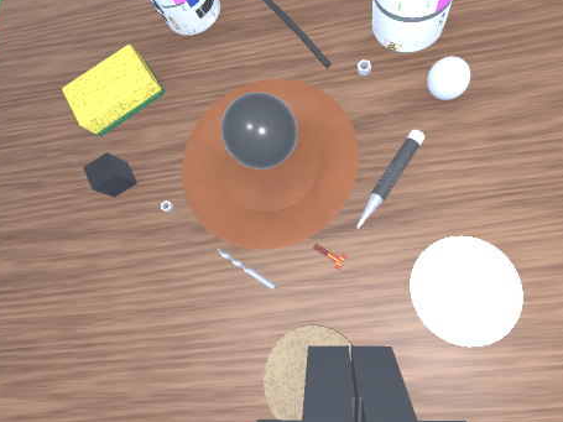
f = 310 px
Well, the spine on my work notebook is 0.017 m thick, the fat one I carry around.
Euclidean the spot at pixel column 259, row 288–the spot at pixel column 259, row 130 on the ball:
0.141 m
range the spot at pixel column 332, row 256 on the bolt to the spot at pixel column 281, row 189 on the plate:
0.082 m
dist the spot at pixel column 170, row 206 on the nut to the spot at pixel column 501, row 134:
0.327 m
